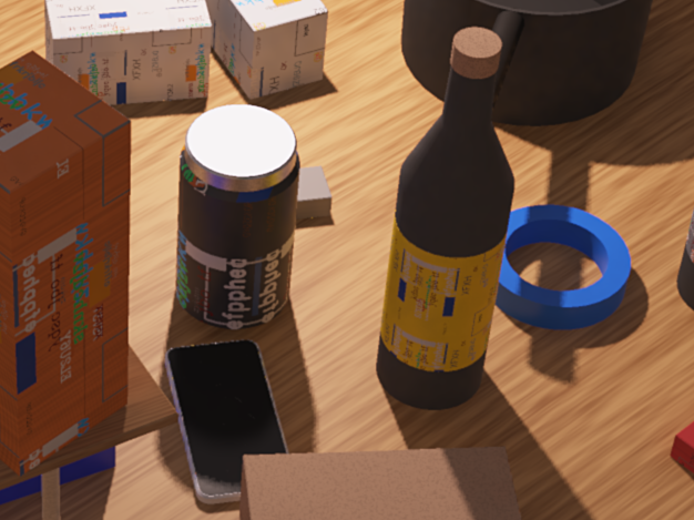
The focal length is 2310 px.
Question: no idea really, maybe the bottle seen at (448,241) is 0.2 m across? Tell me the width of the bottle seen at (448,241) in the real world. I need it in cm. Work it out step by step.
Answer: Distance ~ 152.0 cm
Edges: (394, 208), (507, 227)
Span in pixels = sqrt((507 - 394)**2 + (227 - 208)**2) = 115 px
Actual span = distance * span in pixels / focal length = 152.0 * 115 / 2310 = 7.6 cm
